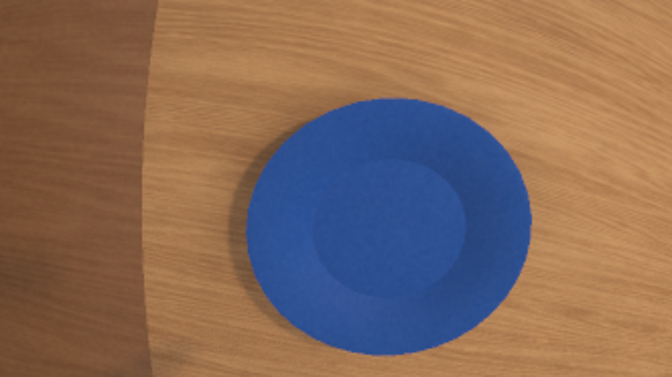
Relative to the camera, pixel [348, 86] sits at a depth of 19.5 cm.
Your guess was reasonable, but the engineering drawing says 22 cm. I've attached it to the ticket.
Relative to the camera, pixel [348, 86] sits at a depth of 22 cm.
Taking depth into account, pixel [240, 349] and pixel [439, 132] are 19.9 cm apart.
